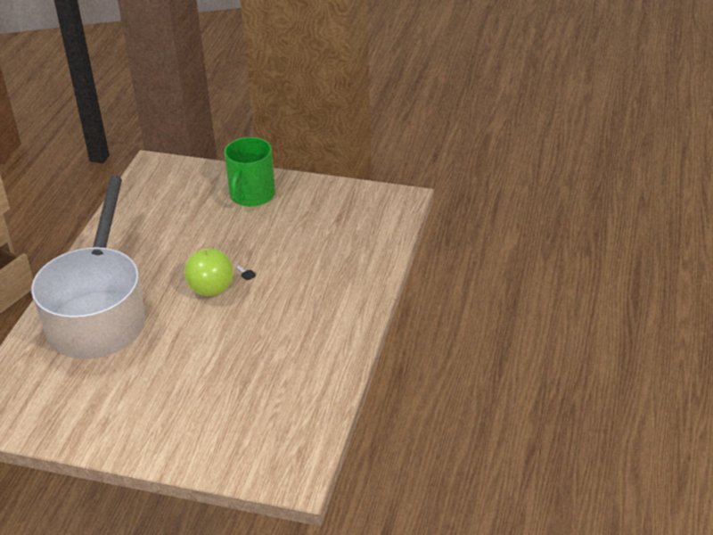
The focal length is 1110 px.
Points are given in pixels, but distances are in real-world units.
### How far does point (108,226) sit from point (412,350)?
~1.34 m.

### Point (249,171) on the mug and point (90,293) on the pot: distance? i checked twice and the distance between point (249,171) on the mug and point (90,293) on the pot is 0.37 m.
0.37 m.

